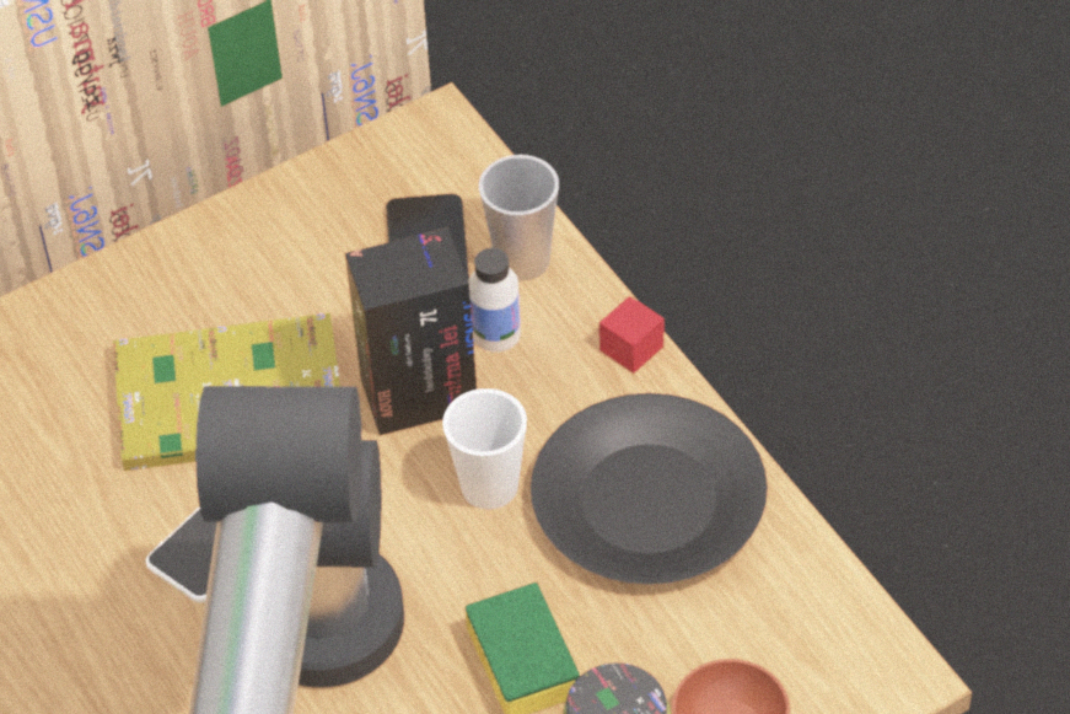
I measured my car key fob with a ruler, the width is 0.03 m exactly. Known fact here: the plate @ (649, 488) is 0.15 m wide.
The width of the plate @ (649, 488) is 0.15 m.
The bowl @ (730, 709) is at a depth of 1.81 m.
